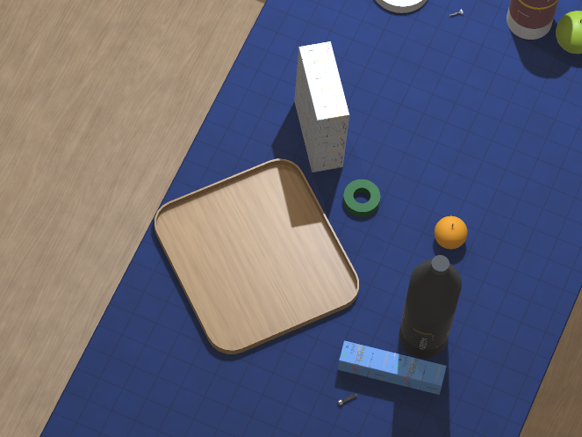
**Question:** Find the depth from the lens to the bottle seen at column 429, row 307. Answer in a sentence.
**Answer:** The camera is 3.76 meters from the bottle seen at column 429, row 307.

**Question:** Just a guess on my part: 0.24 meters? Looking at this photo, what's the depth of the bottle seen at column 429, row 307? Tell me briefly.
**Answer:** Close to 3.76 meters.

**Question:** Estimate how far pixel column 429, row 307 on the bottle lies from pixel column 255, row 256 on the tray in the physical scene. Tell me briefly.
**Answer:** Just about 0.41 meters.

